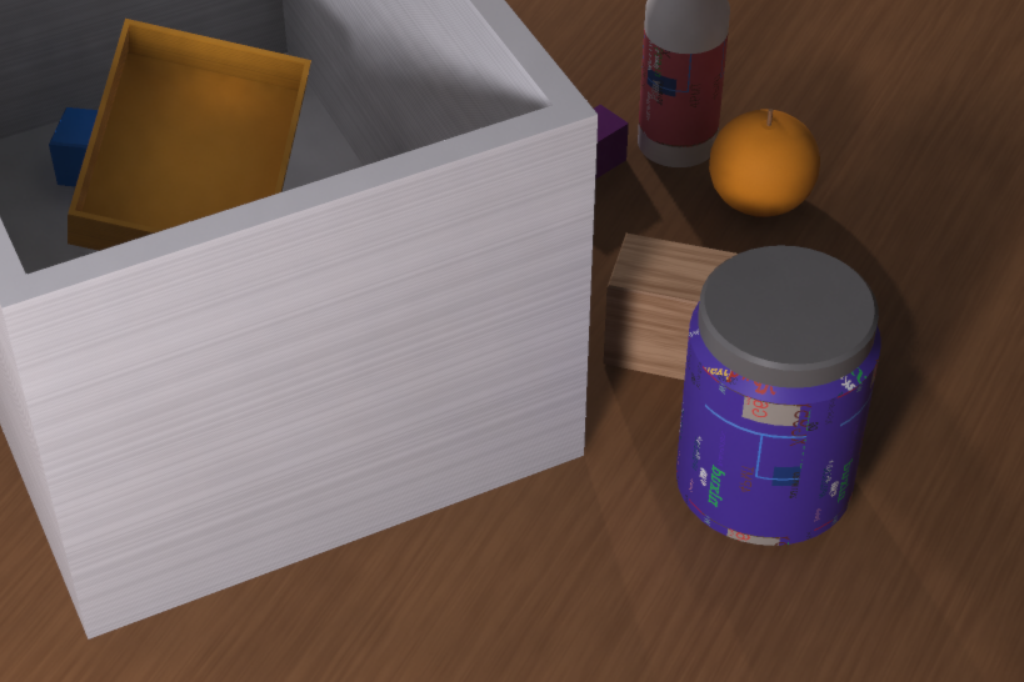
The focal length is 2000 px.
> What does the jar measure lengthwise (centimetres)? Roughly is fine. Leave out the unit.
14
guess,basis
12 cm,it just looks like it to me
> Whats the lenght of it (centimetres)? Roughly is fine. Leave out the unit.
14
